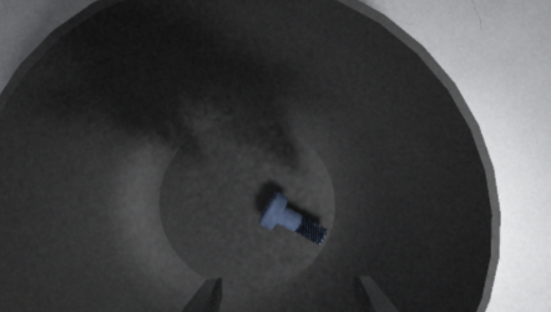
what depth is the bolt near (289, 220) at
0.195 m
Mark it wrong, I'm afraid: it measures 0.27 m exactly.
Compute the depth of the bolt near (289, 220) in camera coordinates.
0.27 m
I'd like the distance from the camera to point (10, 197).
0.238 m
